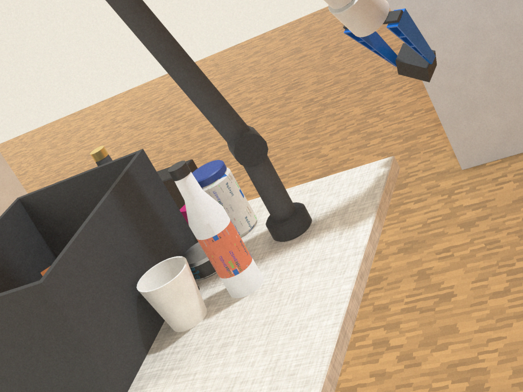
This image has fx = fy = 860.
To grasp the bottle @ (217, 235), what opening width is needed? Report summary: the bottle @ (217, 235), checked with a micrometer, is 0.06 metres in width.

0.06 metres

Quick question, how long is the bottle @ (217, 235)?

0.24 metres

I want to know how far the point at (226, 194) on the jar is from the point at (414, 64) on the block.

0.39 metres

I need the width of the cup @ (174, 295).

0.08 metres

